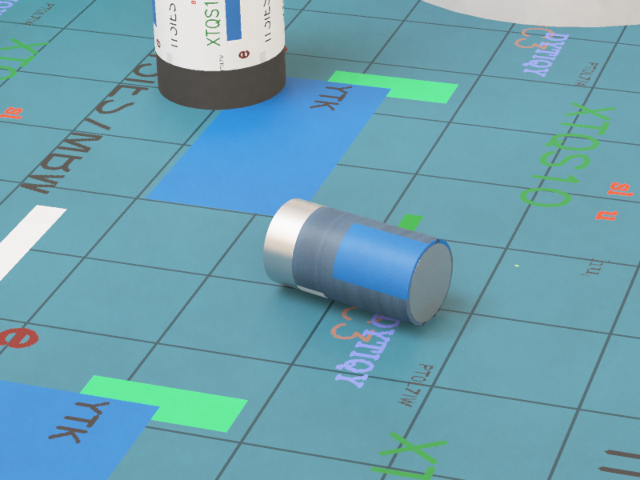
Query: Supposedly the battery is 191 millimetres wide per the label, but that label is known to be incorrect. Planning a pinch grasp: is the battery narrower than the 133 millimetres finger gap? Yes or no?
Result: yes
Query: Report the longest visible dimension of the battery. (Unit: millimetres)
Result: 55 millimetres
